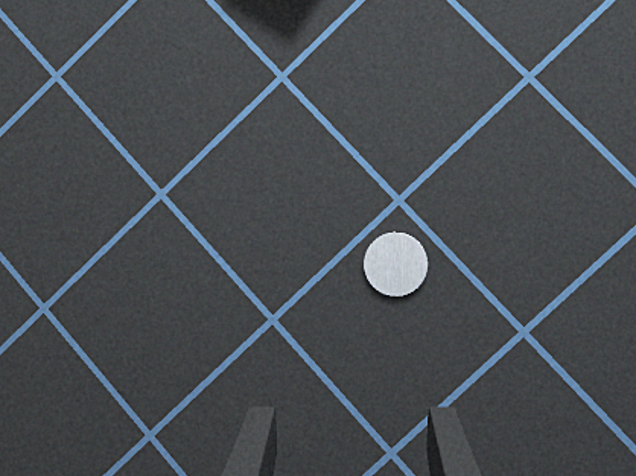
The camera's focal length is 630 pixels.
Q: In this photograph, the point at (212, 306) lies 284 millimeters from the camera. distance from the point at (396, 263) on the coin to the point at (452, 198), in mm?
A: 37 millimeters
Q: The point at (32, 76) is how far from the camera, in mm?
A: 301 millimeters
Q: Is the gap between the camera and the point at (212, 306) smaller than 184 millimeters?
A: nope
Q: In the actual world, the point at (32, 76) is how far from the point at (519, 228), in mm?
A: 232 millimeters
